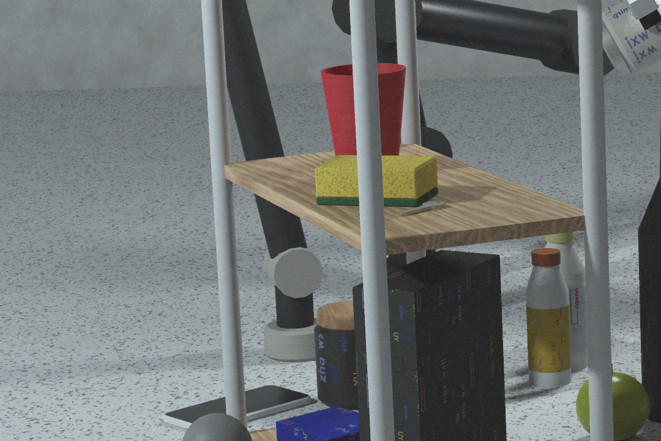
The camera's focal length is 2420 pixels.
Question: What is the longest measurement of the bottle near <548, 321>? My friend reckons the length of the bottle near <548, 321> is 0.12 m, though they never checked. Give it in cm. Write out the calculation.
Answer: Depth ≈ 249.3 cm
Opposite edges: (545, 248), (550, 386)
Size in the image = √((550 - 545)² + (386 - 248)²) = 138 px
Real size = depth × size in the image / focal length = 249.3 × 138 / 2420 = 14.2 cm
